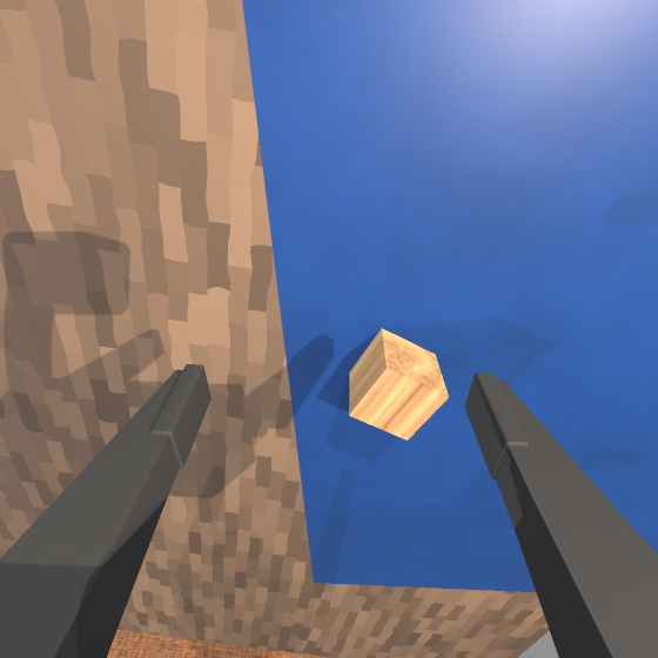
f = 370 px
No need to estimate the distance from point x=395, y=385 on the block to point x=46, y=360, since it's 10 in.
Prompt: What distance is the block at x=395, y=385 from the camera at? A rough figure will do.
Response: 8 in

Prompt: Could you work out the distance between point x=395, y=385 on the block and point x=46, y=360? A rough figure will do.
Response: 10 in

